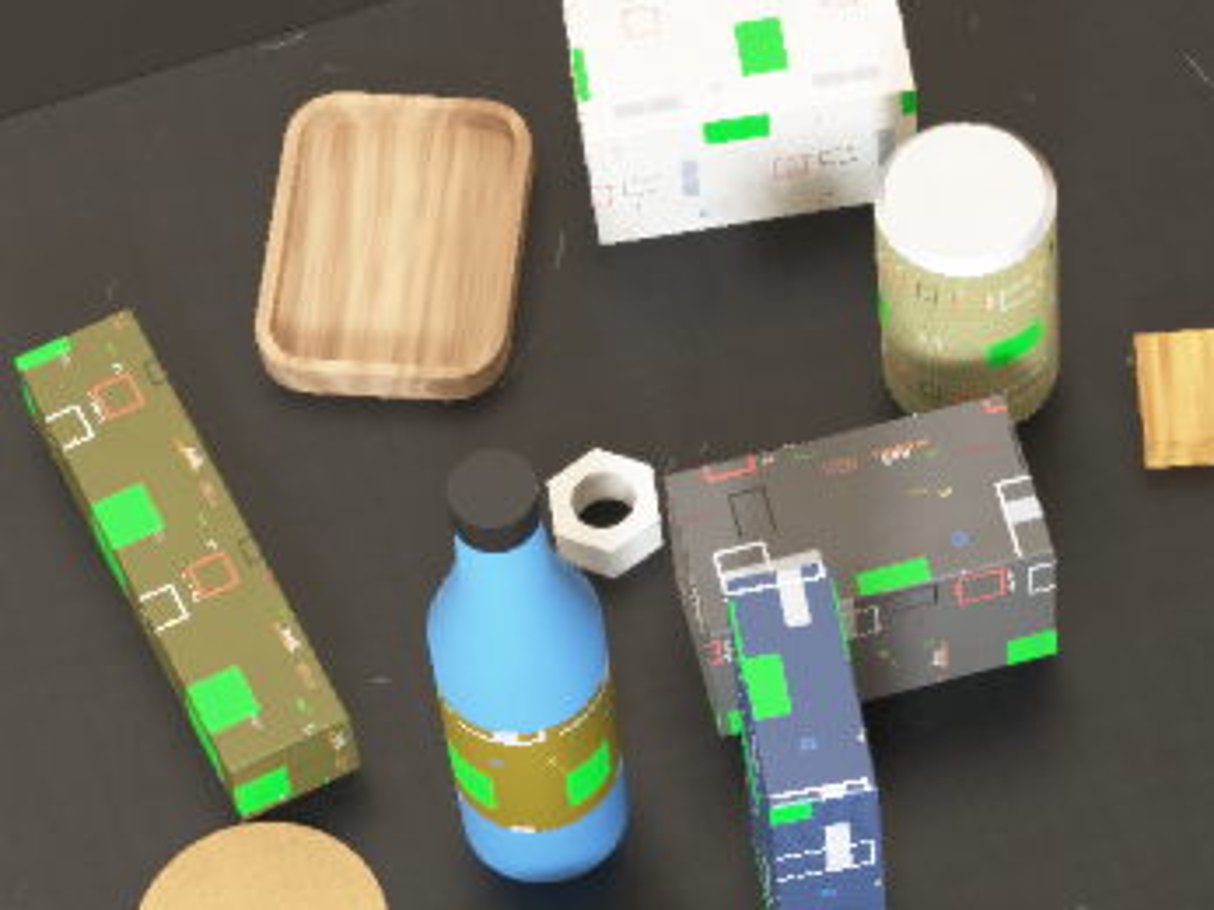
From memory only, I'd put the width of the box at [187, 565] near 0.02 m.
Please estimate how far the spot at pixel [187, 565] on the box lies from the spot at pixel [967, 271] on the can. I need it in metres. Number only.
0.3
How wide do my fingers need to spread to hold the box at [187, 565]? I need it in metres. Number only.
0.05
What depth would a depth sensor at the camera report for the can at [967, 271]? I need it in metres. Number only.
2.19
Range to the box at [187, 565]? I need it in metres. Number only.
2.22
